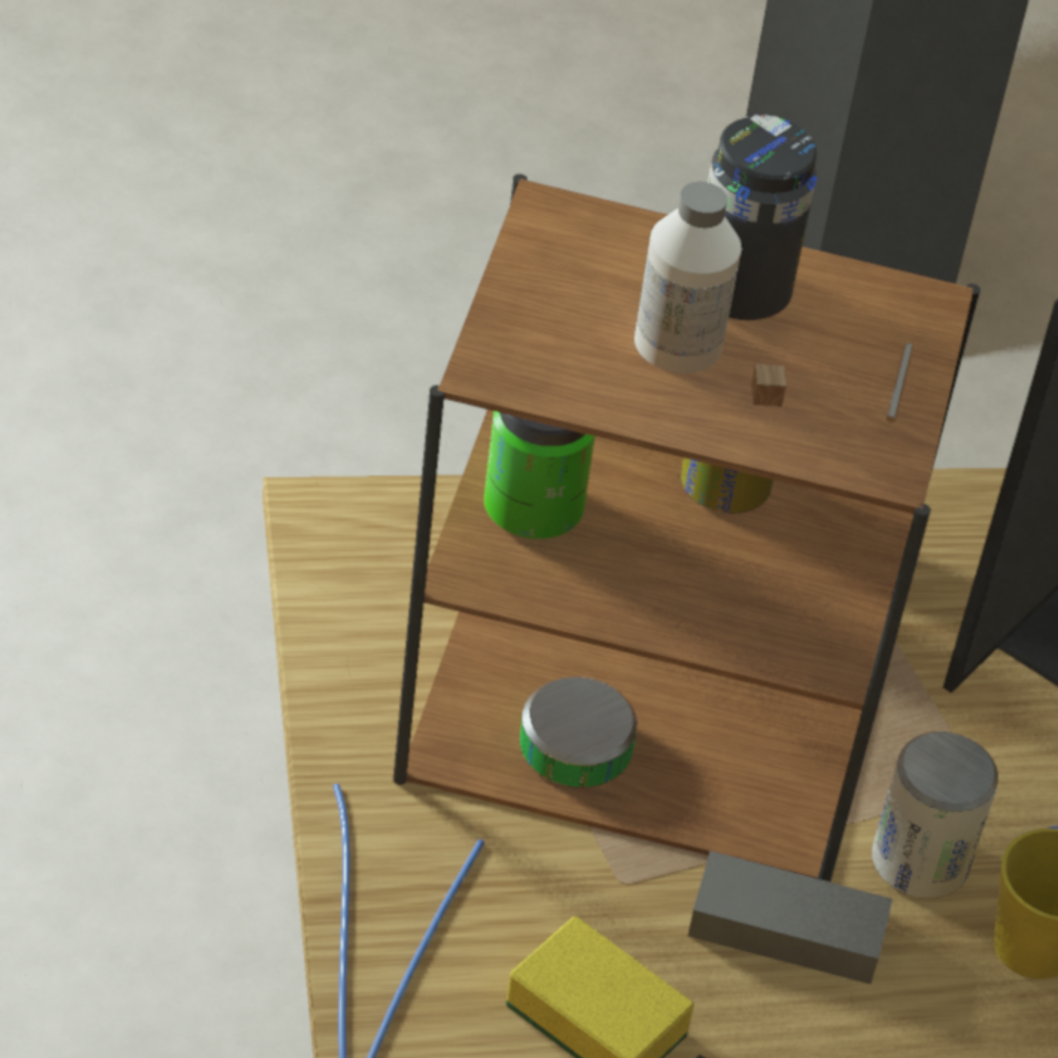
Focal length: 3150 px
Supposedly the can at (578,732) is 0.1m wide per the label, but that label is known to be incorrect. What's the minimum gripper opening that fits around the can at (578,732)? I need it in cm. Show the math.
Depth ≈ 230.8 cm
Edges: (523, 724), (633, 740)
Size in the image = √((633 − 523)² + (740 − 724)²) = 111 px
Actual size = depth × size in the image ÷ focal length = 230.8 × 111 ÷ 3150 = 8.1 cm
